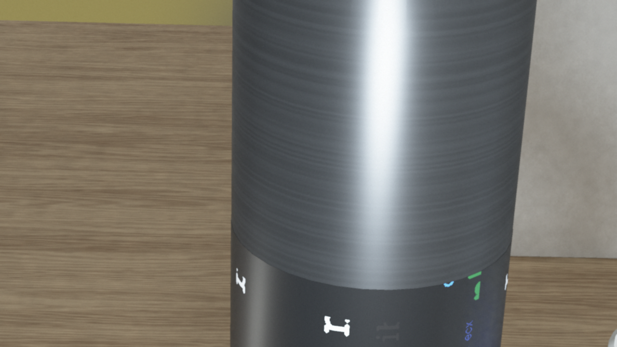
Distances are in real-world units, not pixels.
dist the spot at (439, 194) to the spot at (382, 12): 5.6 centimeters
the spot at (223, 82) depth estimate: 476.6 centimeters
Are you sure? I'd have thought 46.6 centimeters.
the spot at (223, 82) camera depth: 476.6 centimeters
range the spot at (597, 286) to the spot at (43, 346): 142.5 centimeters
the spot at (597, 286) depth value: 352.5 centimeters
